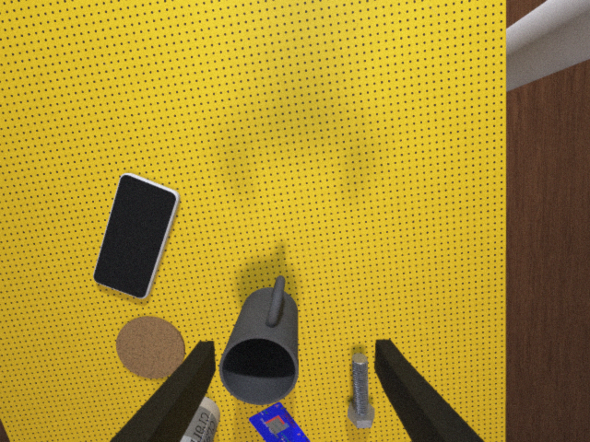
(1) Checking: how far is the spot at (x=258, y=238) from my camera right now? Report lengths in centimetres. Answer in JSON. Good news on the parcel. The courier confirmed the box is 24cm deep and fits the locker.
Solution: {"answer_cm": 31}
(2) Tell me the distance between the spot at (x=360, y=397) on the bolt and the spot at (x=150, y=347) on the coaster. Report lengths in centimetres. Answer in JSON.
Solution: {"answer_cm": 28.1}
